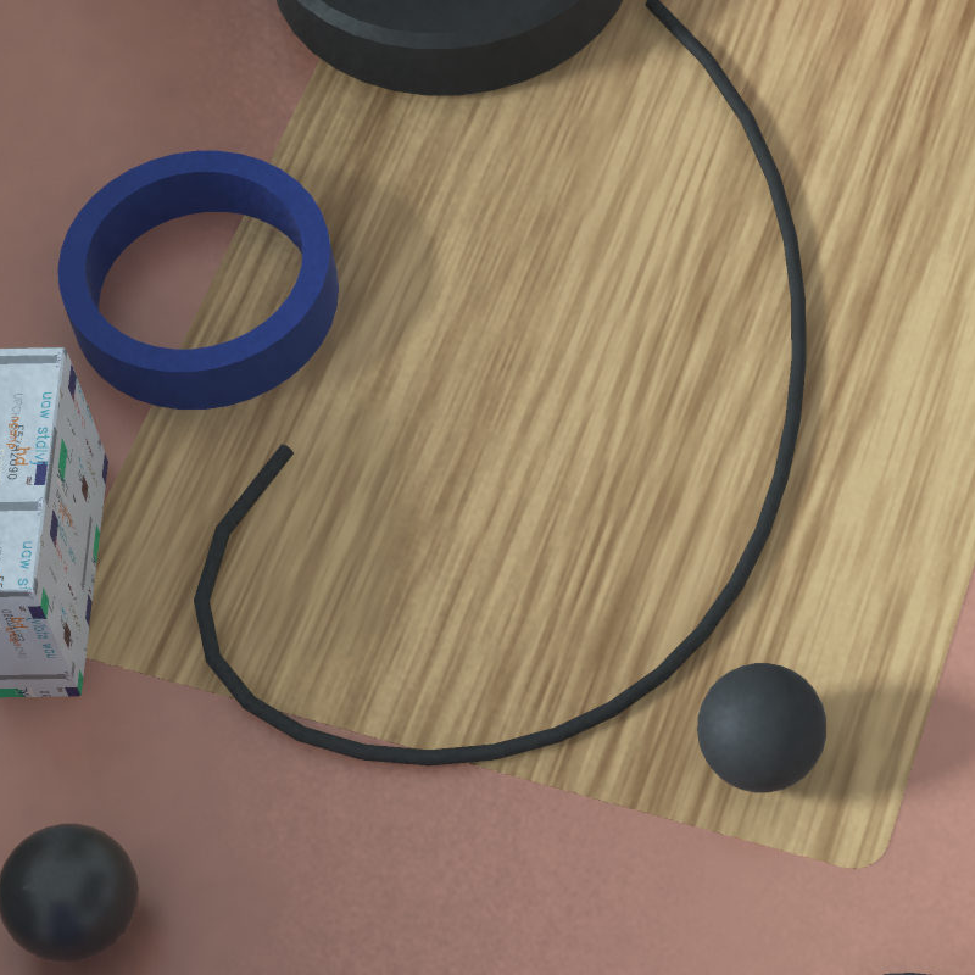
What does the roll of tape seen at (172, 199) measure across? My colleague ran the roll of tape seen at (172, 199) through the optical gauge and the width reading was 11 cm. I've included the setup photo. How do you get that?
True size ≈ 11.0 cm (given)
So the width is 11.0 cm.
